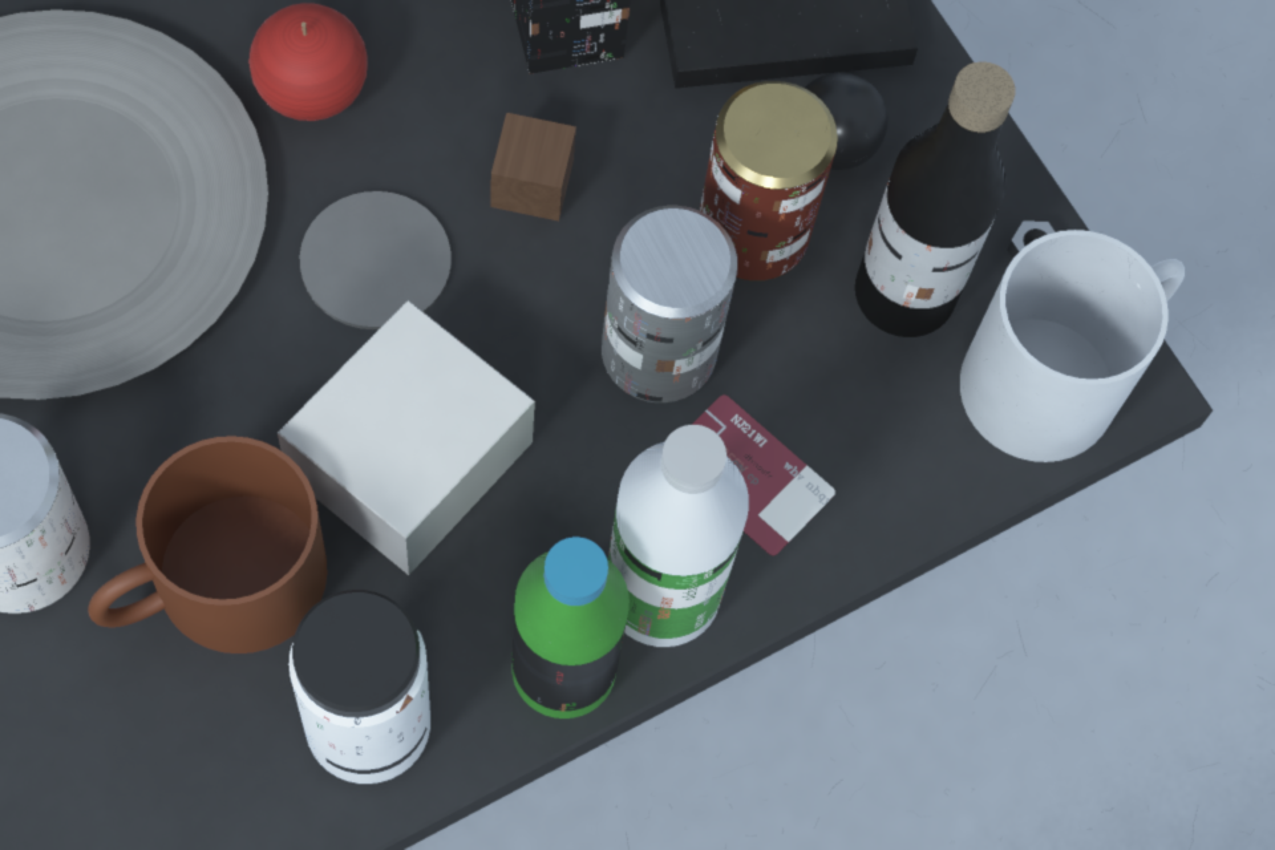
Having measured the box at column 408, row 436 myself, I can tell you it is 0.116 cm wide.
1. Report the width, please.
I think there's been a mix-up: it looks like 0.116 metres, not 0.116 cm.
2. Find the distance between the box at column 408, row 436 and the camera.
1.247 metres
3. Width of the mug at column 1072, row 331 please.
0.088 metres
